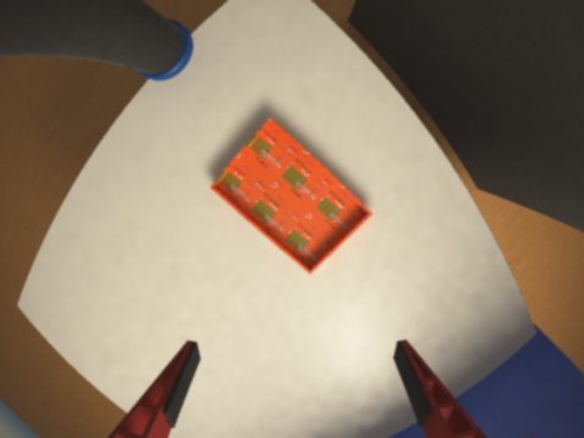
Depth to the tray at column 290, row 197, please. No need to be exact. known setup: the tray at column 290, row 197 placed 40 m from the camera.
That 40 m doesn't fit this picture. I'd estimate 40 centimetres.
